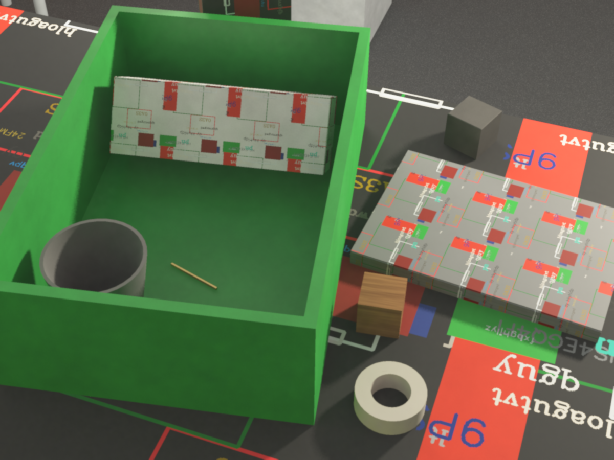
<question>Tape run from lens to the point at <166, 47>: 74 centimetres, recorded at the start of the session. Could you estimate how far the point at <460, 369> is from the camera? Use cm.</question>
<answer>About 60cm</answer>
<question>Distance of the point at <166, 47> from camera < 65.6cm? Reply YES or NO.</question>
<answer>NO</answer>
